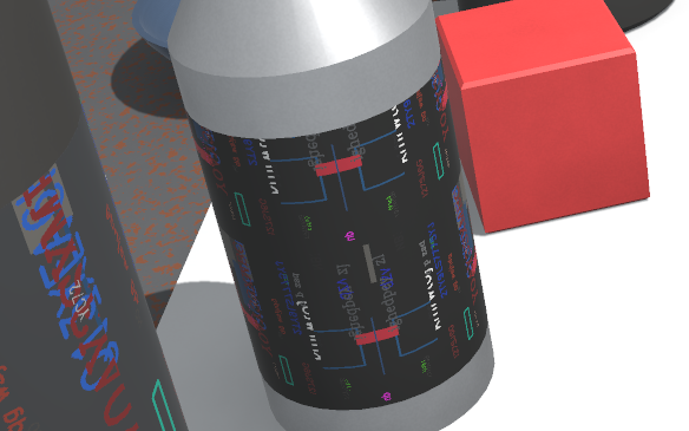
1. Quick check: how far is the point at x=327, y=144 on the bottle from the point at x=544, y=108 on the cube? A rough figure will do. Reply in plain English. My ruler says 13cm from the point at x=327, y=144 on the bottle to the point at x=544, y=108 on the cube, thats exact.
13cm
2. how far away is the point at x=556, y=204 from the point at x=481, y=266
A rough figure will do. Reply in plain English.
I get 3cm.
